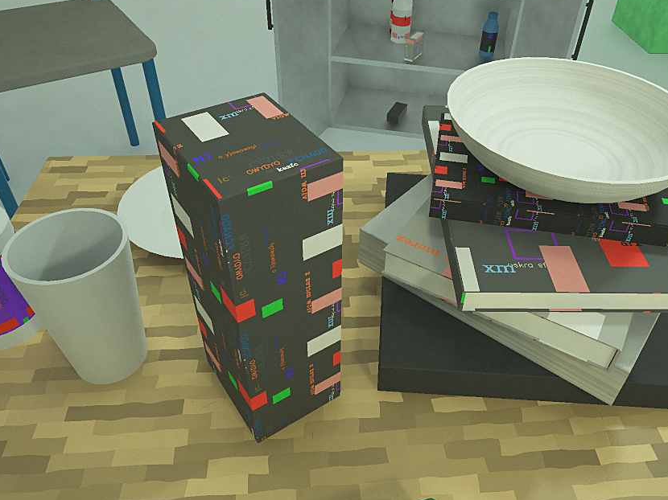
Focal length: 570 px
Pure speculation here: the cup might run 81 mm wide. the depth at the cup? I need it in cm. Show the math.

Real size ≈ 6.5 cm
Opposite edges: (43, 324), (132, 261)
Size in pixels = sqrt((132 - 43)^2 + (324 - 261)^2) = 109 px
Distance from the camera = focal length * real size / size in pixels = 570 * 6.5 / 109 = 34.0 cm
